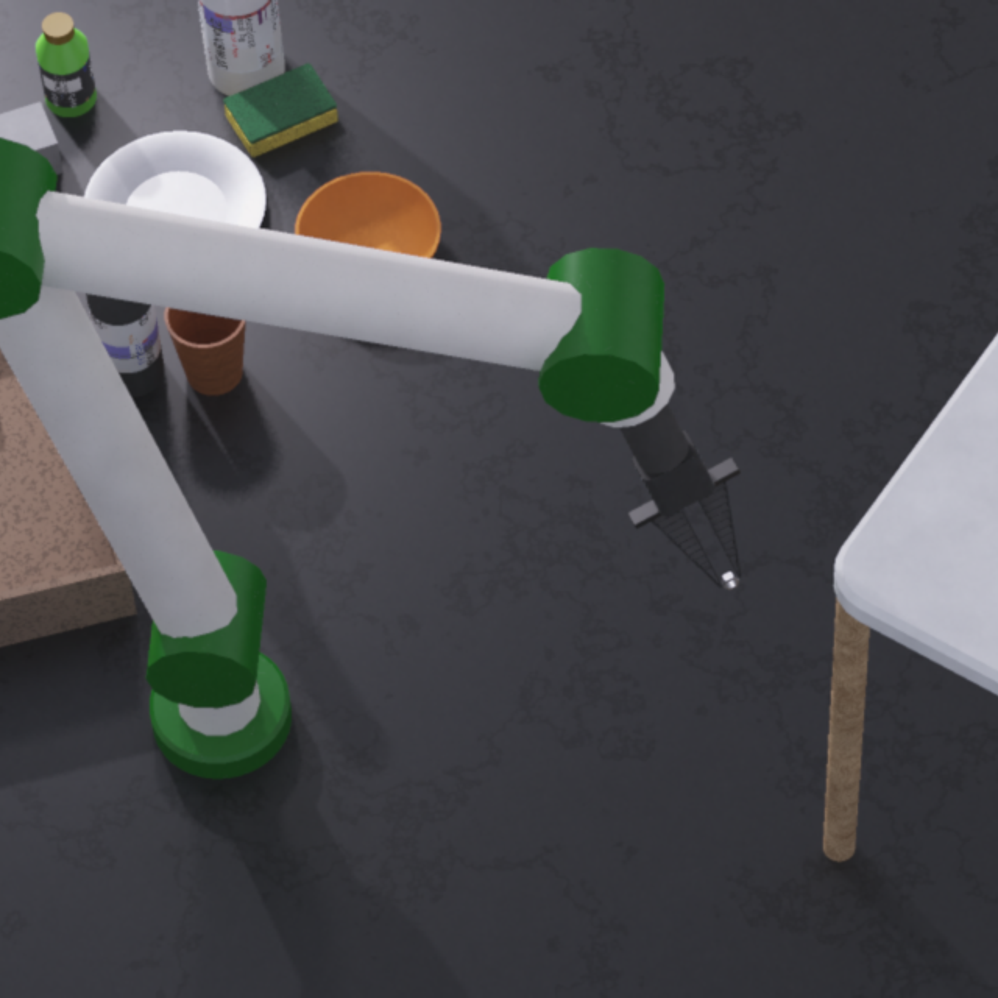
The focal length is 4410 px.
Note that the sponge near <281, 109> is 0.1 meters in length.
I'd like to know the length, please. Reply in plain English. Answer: The answer is 0.1 meters.
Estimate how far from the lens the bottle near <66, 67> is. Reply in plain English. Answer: Depth: 4.3 meters.
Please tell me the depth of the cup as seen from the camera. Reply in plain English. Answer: It's 4.1 meters away.
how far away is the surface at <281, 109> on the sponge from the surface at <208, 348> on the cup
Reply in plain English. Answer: It comes to 0.3 meters.
